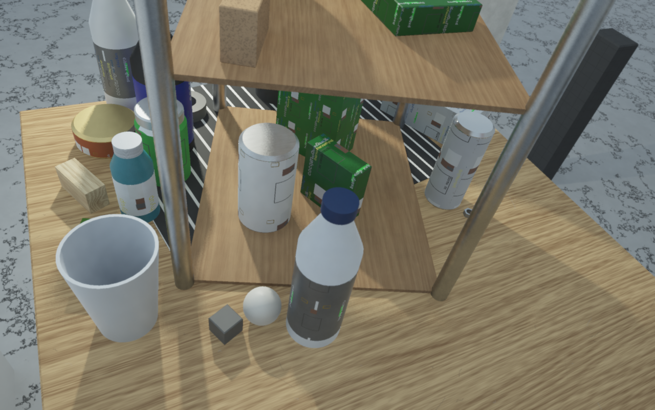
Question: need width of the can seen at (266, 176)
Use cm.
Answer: 6.3 cm.

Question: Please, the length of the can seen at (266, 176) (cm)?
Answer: 13.1 cm.

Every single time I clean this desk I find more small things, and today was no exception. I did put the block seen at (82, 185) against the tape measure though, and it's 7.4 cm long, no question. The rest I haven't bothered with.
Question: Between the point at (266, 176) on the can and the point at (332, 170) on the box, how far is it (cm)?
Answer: 9.5 cm.

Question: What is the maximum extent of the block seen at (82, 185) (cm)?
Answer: 7.4 cm.

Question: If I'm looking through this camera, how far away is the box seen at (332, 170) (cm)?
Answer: 57.5 cm.

